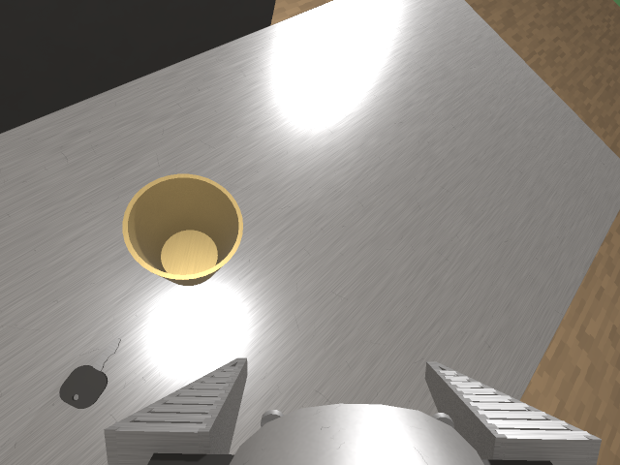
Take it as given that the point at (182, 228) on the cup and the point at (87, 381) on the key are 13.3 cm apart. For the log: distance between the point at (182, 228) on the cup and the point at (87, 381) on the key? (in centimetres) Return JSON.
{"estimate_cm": 13.3}

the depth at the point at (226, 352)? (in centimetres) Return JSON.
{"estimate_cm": 27.8}

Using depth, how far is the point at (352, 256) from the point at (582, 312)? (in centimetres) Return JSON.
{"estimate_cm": 190}

